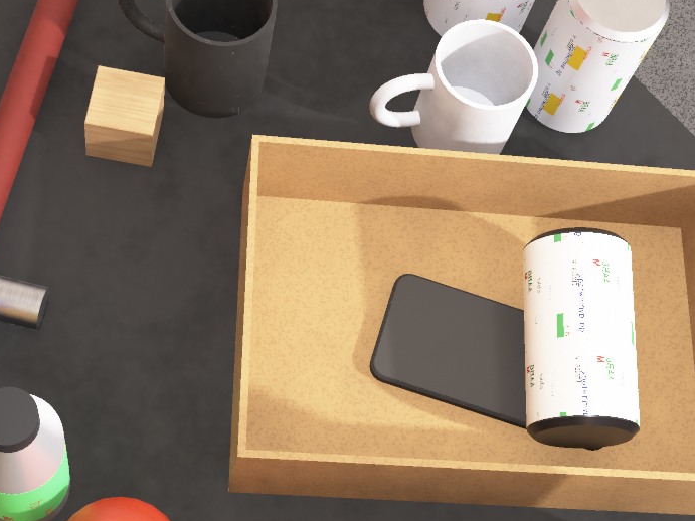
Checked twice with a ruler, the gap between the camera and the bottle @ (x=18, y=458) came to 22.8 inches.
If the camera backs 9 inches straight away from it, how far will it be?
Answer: It works out to 31.8 inches.
